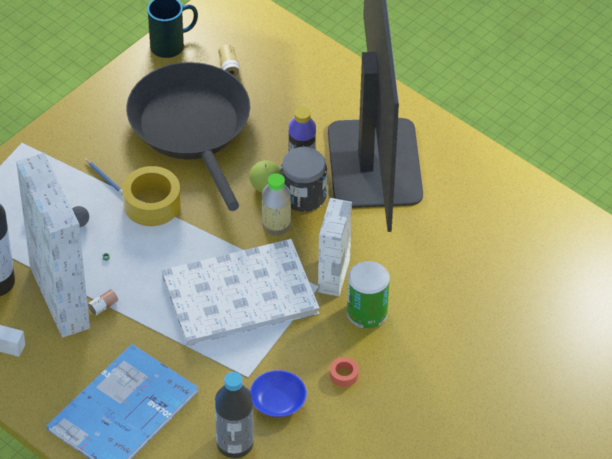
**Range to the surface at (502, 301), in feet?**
13.9

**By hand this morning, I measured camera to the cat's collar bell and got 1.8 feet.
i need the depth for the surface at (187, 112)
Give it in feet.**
14.9

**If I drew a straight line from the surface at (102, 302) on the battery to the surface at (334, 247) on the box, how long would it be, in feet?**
1.4

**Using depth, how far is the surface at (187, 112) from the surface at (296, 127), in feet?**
0.9

